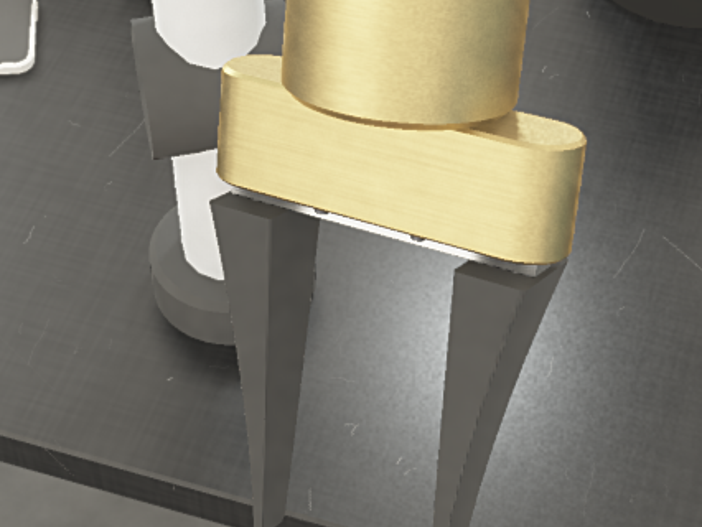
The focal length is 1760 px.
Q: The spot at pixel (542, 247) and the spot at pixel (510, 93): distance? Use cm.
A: About 4.7 cm apart.
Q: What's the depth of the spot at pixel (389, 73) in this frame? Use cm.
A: I'd say 49.5 cm.
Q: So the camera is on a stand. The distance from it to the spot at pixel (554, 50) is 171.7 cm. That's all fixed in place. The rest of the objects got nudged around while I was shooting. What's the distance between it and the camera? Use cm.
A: It's 171.7 cm.
